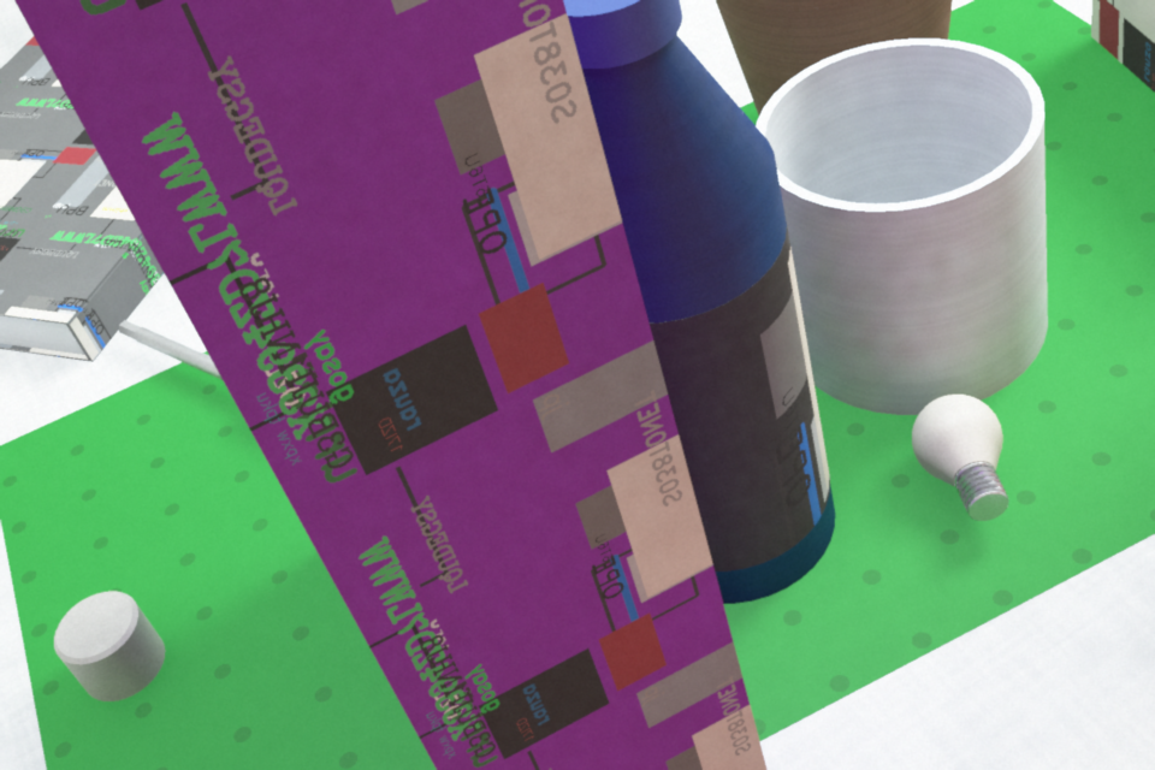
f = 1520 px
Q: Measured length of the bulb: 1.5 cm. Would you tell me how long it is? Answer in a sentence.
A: The span of the bulb along its longest direction is 1.5 cm.
